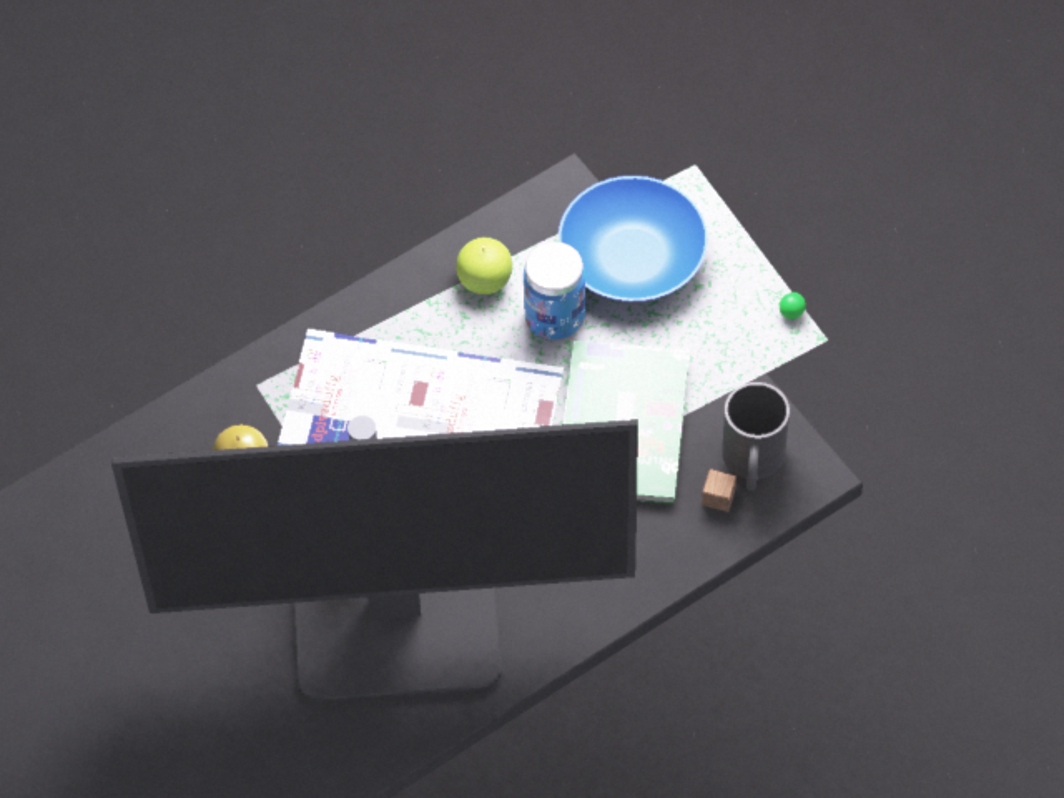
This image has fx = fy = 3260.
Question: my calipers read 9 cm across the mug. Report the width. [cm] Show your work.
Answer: Actual size ≈ 9.0 cm (as stated)
Answer: 9.0 cm
